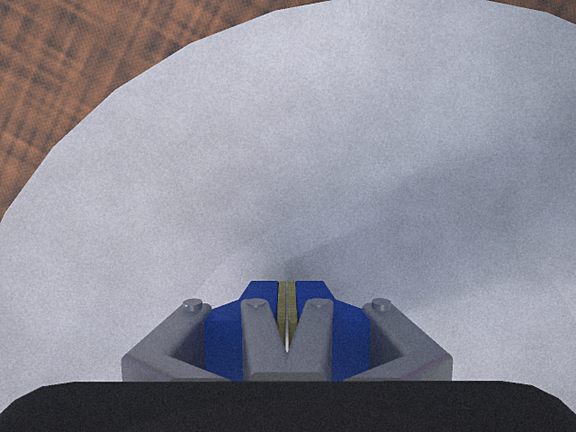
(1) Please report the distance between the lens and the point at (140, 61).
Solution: ~122 mm
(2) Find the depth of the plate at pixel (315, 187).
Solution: ~123 mm
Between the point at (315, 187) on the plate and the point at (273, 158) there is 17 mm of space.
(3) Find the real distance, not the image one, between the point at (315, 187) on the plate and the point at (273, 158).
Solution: 17 mm
